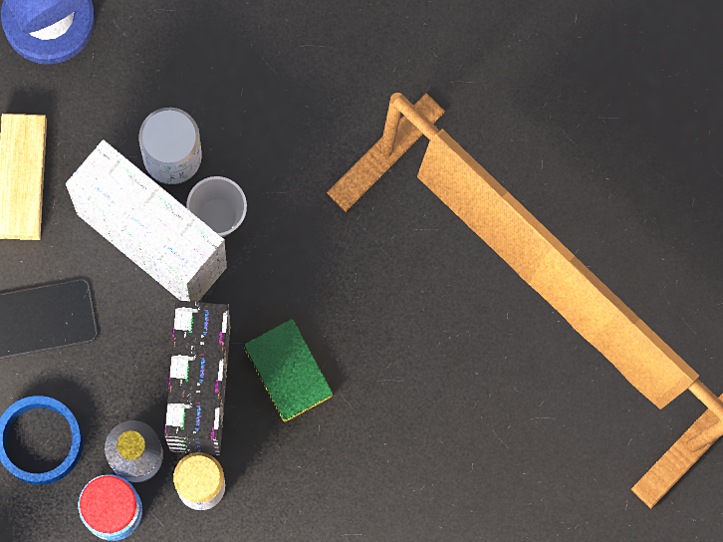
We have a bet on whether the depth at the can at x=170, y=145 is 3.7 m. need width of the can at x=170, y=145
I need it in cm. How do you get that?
Distance from the camera ≈ 334.7 cm
Edge pixels: (141, 149), (199, 142)
Apparent size = √((199 - 141)² + (149 - 142)²) = 58 px
Focal length ≈ 3080 px
Physical size = distance from the camera · apparent size / focal length = 334.7 · 58 / 3080 = 6.3 cm
